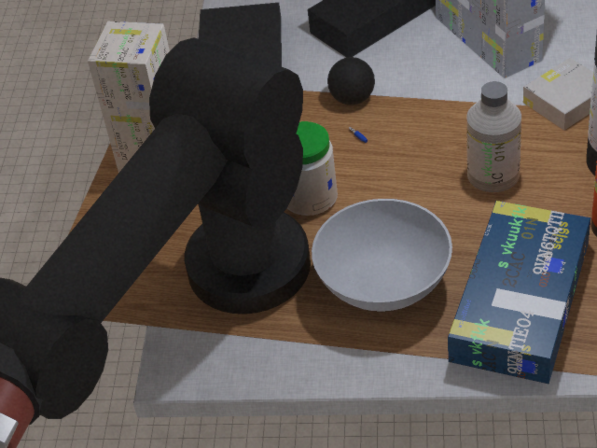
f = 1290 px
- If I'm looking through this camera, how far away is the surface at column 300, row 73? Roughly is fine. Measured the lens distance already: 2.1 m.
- 2.1 m.
